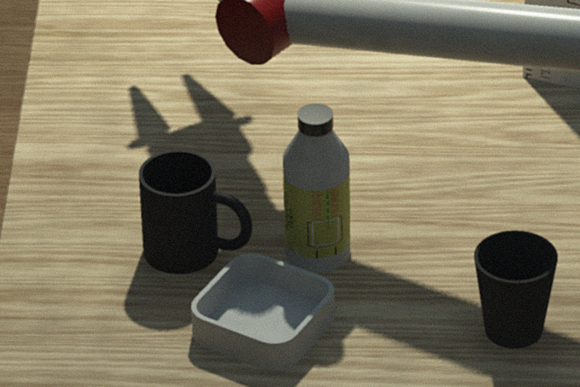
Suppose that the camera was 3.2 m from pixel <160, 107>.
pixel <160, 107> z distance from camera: 3.2 m
